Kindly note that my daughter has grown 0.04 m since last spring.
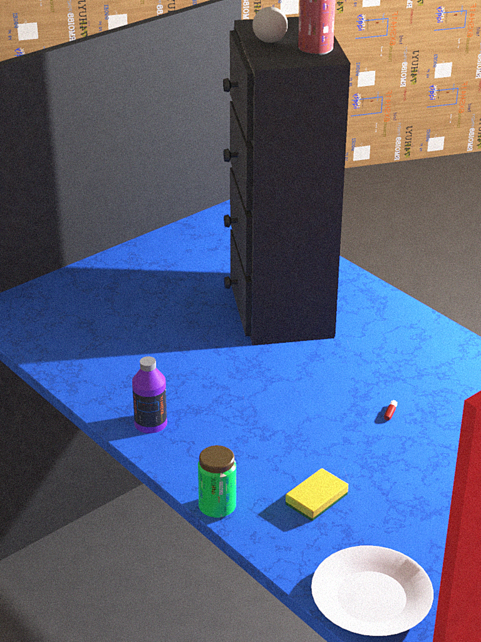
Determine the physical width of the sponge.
approximately 0.07 m
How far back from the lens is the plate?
approximately 2.07 m
